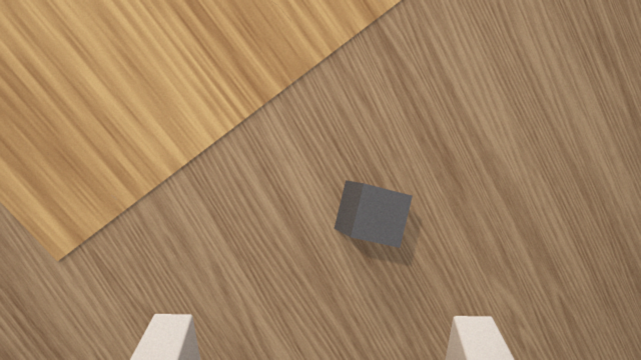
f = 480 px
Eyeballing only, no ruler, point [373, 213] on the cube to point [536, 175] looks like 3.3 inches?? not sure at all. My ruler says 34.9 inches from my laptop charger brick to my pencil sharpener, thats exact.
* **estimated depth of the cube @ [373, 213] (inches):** 8.7
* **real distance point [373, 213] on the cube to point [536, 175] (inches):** 4.5
